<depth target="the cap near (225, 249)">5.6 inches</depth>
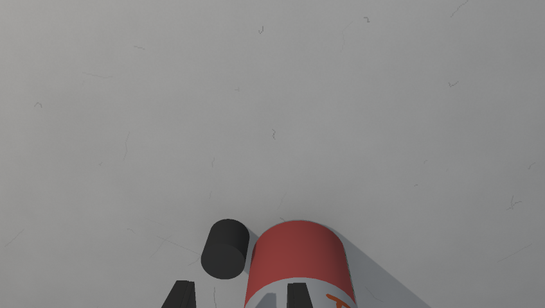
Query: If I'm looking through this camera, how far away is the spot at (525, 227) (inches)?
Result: 6 inches
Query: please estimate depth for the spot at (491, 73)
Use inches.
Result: 5.1 inches
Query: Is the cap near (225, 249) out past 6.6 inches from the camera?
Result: nope
